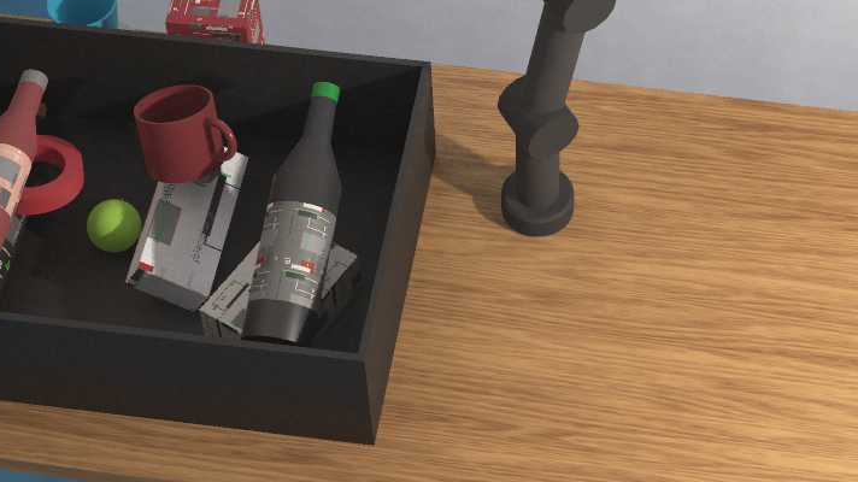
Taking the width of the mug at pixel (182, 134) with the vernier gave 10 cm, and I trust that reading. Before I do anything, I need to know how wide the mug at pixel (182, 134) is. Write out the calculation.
Physical span = 10.0 cm (your figure)
There's nothing to calculate: the width is 10.0 cm.
